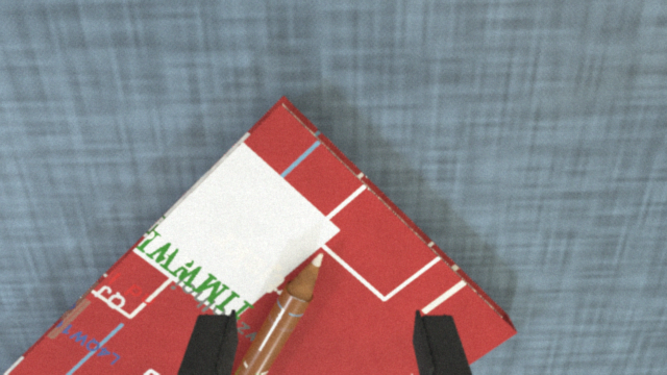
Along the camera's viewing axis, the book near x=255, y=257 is 0.173 m out.
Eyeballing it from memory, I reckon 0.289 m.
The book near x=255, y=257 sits 0.173 m from the camera.
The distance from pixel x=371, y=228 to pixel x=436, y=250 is 0.032 m.
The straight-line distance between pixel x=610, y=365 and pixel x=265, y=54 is 0.196 m.
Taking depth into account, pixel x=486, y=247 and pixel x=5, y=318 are 0.194 m apart.
